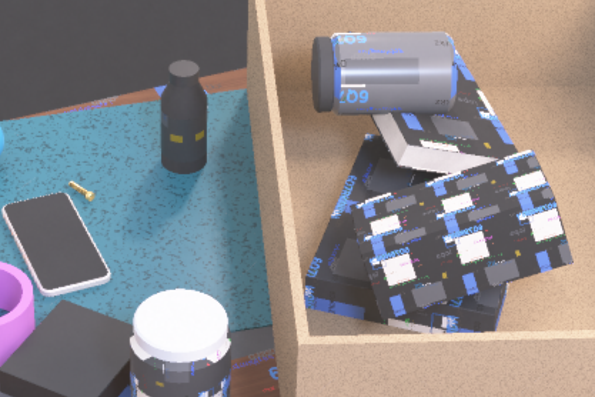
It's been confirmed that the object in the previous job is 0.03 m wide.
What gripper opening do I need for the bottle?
~0.04 m.
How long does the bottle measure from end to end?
~0.12 m.
